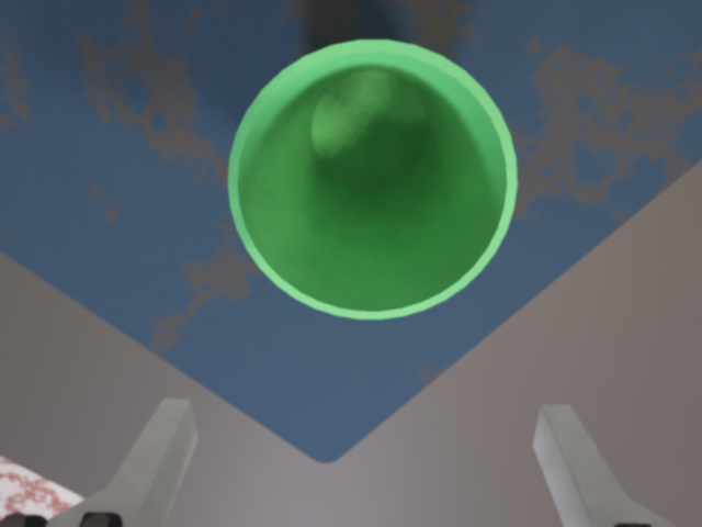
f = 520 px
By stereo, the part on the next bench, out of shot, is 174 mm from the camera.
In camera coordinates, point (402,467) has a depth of 355 mm.
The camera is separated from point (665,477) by 352 mm.
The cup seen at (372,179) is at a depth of 264 mm.
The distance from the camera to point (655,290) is 292 mm.
